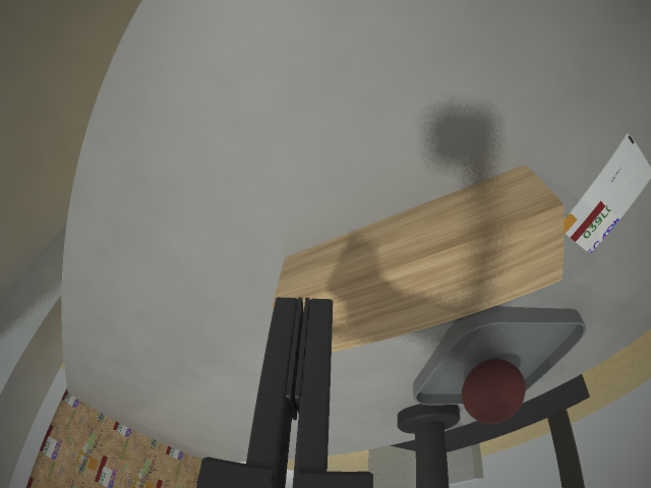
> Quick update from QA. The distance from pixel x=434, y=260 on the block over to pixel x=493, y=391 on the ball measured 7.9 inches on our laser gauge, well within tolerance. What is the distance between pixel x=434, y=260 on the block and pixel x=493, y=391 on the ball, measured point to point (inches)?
It's 7.9 inches.
